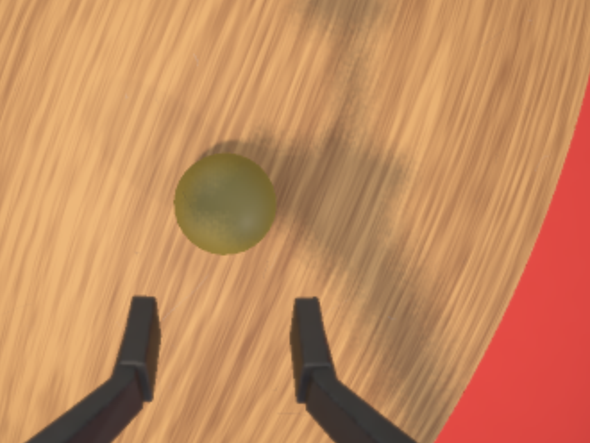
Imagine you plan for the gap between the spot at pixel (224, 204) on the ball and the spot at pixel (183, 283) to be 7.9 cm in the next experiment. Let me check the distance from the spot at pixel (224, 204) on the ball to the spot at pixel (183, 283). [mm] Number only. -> 102
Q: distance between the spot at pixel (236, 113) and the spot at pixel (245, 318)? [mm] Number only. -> 153
